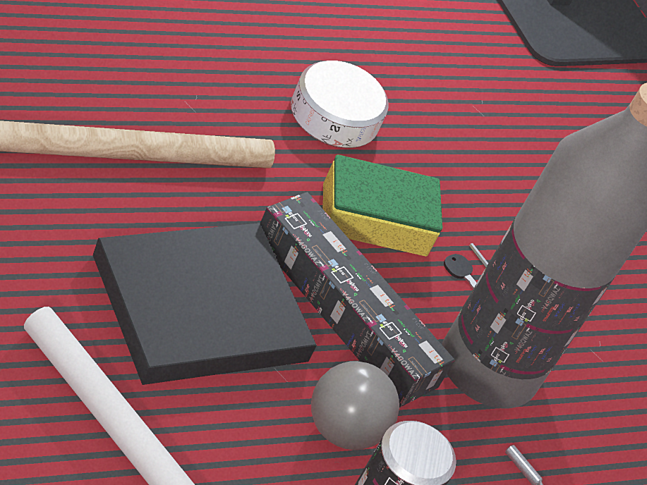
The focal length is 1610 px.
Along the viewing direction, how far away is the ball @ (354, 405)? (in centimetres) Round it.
Roughly 118 cm
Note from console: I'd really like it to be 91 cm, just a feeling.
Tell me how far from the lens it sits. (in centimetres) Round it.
Roughly 118 cm
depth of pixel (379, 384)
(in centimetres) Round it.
Roughly 119 cm
